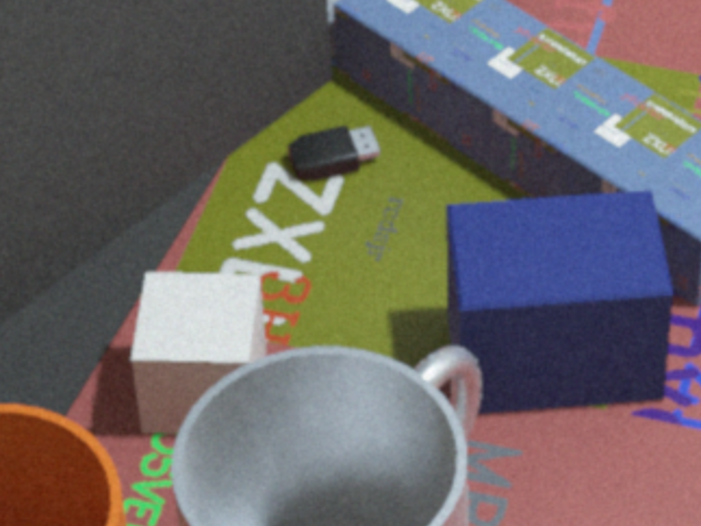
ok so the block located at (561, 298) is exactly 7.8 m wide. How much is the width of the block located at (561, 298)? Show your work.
7.8 m can't be right, so I'll go by the picture.
Depth: about 88.2 cm
Opposite edges: (447, 310), (670, 294)
Size in the image = sqrt((670 - 447)^2 + (310 - 294)^2) = 224 px
Focal length: about 2540 px
Actual size = depth * size in the image / focal length = 88.2 * 224 / 2540 = 7.8 cm
